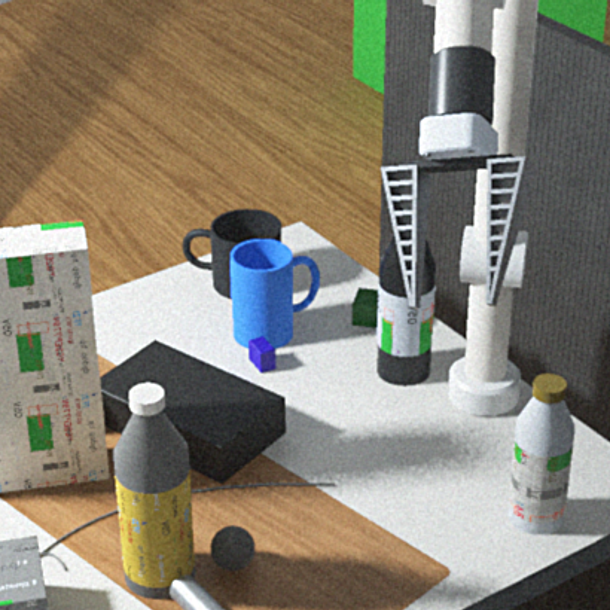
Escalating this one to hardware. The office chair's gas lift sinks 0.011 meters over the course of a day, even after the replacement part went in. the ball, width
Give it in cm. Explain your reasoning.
Distance from the camera ≈ 149.3 cm
Opposite edges: (217, 532), (247, 563)
Apparent size = sqrt((247 - 217)^2 + (563 - 532)^2) = 43 px
Focal length ≈ 1600 px
Real size = distance from the camera * apparent size / focal length = 149.3 * 43 / 1600 = 4.0 cm
